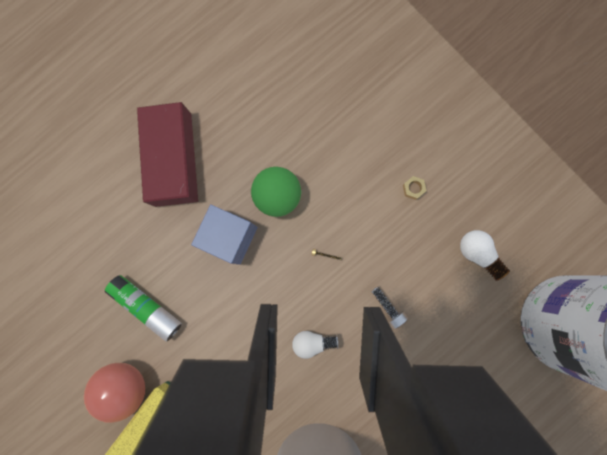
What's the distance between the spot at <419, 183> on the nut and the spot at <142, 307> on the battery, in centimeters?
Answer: About 24.2 centimetres.
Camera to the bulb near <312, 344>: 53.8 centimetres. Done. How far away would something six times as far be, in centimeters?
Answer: 322.8 centimetres.
